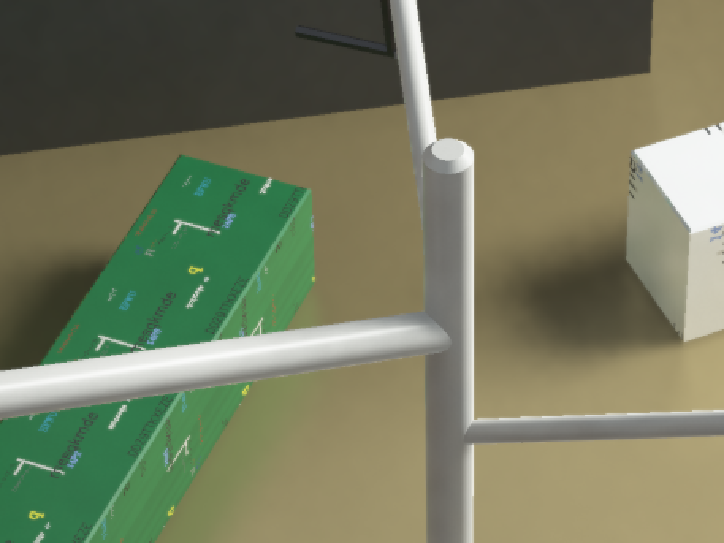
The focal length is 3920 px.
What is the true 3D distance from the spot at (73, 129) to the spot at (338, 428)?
15 cm
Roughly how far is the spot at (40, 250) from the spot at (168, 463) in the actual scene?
12 cm
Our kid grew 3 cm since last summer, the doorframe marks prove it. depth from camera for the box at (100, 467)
105 cm
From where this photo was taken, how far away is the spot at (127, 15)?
117 cm
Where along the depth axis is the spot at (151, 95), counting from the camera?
119 cm
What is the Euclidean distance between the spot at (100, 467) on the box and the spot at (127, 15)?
18 cm
